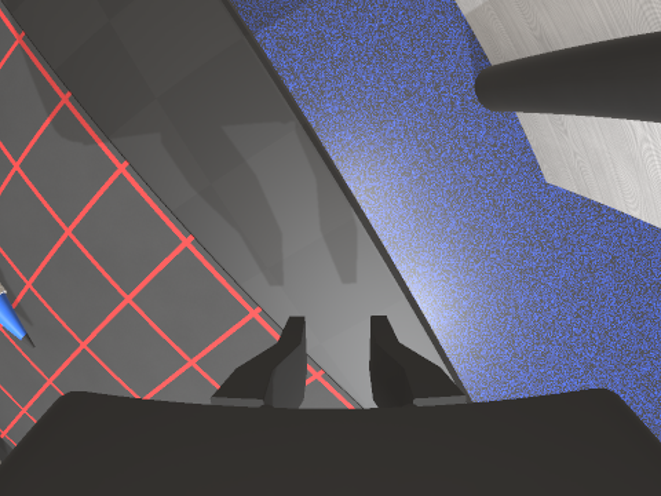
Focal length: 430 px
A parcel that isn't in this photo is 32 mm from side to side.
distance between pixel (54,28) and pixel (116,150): 66 mm
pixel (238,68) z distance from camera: 150 mm
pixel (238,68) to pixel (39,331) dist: 165 mm
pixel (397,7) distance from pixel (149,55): 673 mm
